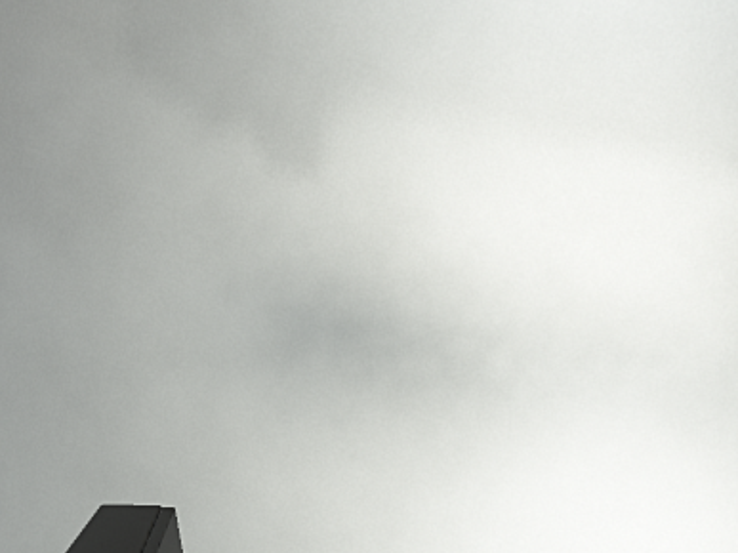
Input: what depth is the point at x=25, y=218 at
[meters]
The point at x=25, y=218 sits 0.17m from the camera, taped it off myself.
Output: Using the given value, 0.17m.
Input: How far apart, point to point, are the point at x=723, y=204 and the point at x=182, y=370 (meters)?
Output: Straight line: 0.098m.
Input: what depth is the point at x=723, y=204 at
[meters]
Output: That's 0.129m.
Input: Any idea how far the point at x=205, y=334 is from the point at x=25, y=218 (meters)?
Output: 0.041m
